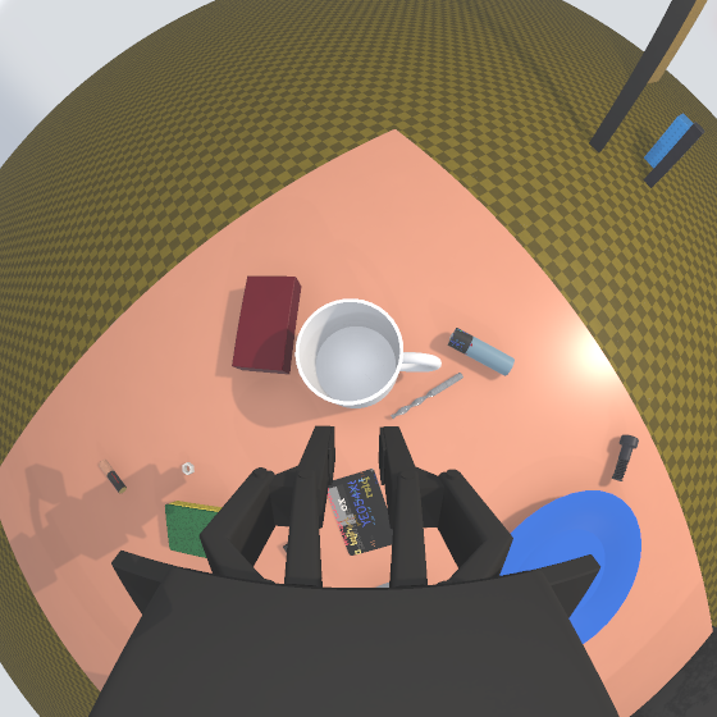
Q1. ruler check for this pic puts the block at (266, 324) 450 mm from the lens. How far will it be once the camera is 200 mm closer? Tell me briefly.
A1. Going by the figure you gave, it's 250 mm.

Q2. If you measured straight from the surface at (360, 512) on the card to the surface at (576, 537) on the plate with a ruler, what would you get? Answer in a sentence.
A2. A straight line from the surface at (360, 512) on the card to the surface at (576, 537) on the plate would be 352 mm long.

